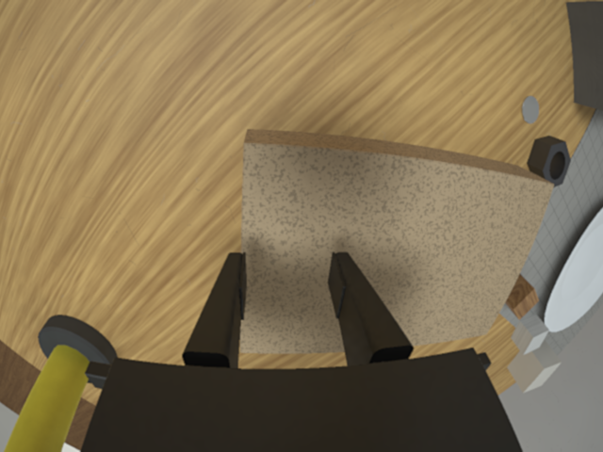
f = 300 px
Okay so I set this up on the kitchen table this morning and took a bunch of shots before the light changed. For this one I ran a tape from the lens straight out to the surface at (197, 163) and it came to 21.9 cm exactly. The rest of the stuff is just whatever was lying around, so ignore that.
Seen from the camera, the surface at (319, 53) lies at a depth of 19.4 cm.
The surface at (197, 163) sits 21.9 cm from the camera.
